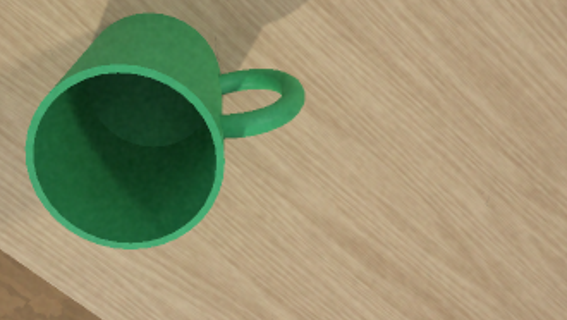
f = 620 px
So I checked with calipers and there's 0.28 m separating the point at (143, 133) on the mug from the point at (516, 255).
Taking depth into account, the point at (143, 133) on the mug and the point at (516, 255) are 0.28 m apart.
